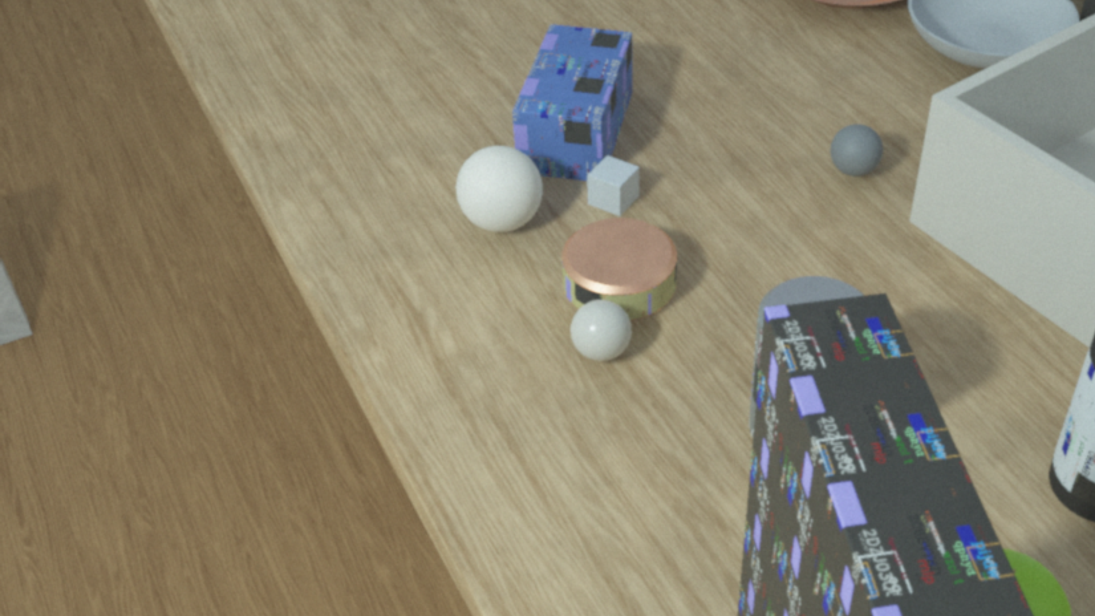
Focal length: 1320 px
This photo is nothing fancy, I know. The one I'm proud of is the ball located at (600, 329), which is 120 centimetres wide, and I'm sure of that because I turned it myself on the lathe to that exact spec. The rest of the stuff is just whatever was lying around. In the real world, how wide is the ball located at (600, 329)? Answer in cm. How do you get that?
120 centimetres can't be right, so I'll go by the picture.
Depth: about 91.2 cm
Edge pixels: (571, 330), (631, 330)
Size in pixels = 631 - 571 = 60 px
Physical size = depth * size in pixels / focal length = 91.2 * 60 / 1320 = 4.1 cm
